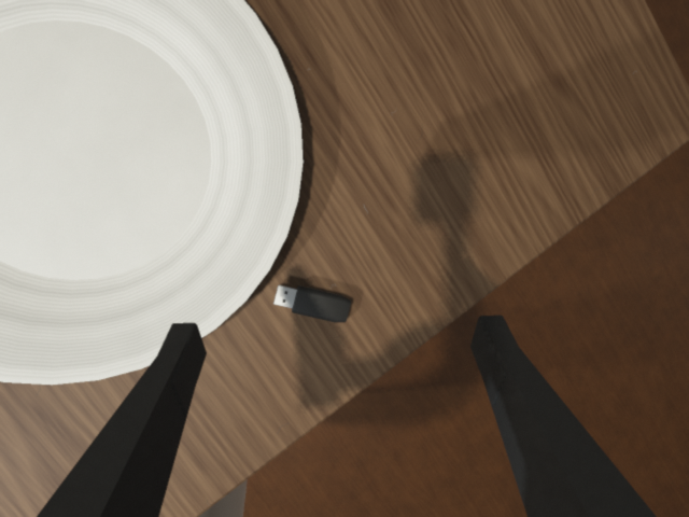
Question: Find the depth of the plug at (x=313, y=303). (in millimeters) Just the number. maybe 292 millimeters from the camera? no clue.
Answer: 234

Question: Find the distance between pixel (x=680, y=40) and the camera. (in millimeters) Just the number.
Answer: 1373

